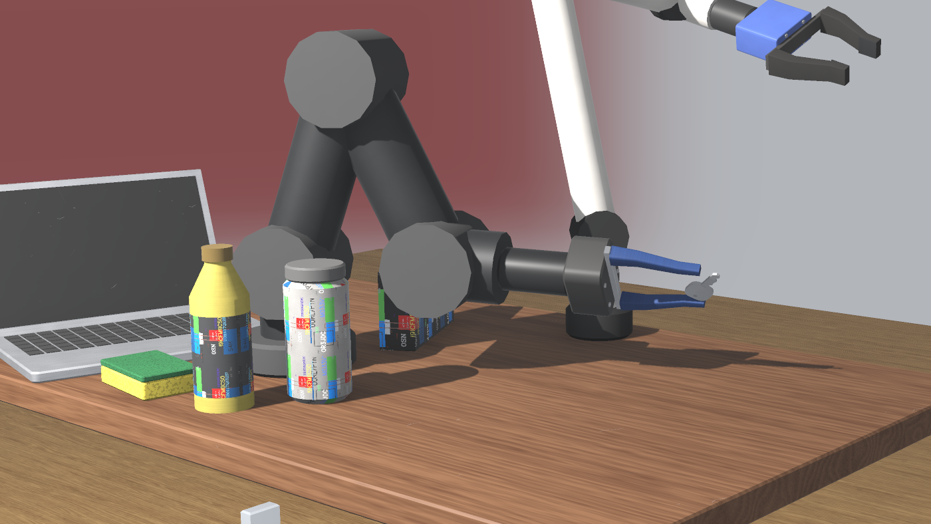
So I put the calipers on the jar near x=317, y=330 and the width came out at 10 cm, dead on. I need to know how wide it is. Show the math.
True size = 10.0 cm (your figure)
Answer: 10.0 cm
